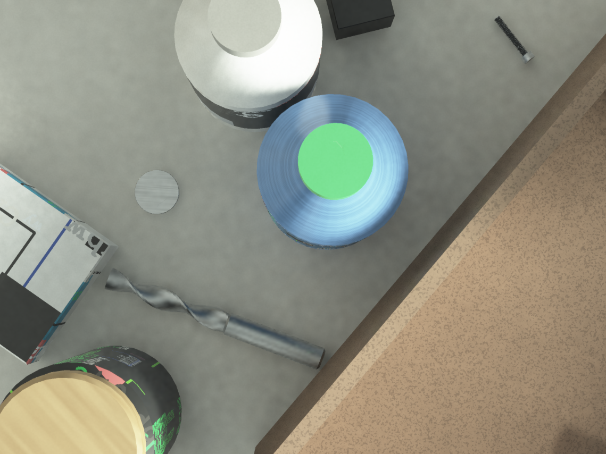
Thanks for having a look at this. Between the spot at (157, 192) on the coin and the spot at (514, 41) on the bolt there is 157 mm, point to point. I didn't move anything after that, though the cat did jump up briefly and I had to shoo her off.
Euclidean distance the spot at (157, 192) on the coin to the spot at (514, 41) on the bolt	157 mm
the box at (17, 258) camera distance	494 mm
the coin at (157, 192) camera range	517 mm
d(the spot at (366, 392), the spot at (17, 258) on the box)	147 mm
